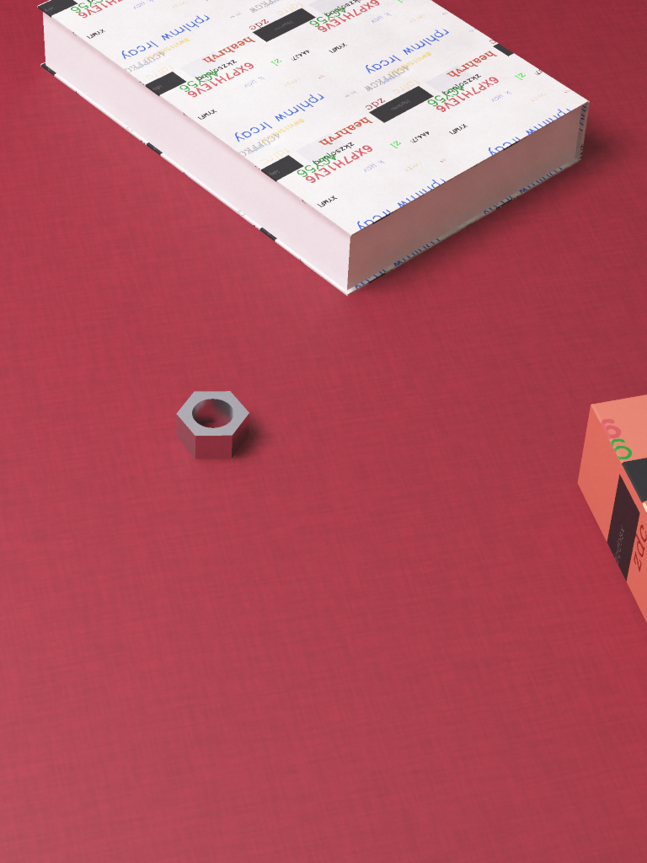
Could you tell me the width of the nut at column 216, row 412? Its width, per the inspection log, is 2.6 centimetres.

2.6 centimetres

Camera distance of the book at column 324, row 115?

The camera is 94.3 centimetres from the book at column 324, row 115.

